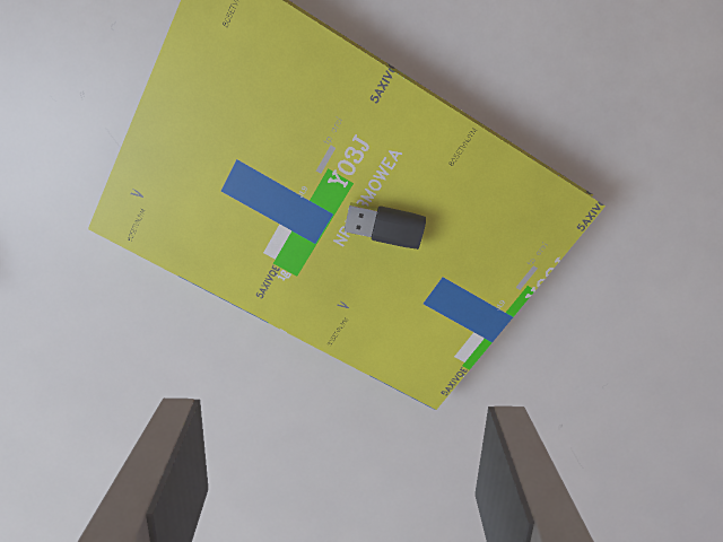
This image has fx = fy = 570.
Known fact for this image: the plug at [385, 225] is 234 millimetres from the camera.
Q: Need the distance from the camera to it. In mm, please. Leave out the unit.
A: 234
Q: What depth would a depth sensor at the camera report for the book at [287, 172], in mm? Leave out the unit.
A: 237
